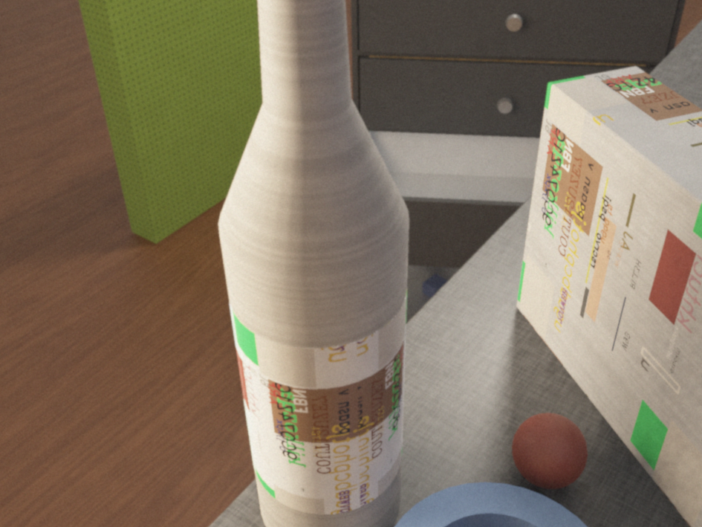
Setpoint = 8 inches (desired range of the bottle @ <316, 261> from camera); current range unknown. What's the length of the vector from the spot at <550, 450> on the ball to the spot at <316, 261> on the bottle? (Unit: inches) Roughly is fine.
8 inches
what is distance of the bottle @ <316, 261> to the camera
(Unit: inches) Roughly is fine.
11 inches
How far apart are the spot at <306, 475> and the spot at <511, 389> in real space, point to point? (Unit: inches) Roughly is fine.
7 inches
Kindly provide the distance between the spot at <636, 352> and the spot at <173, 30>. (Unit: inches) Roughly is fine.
62 inches
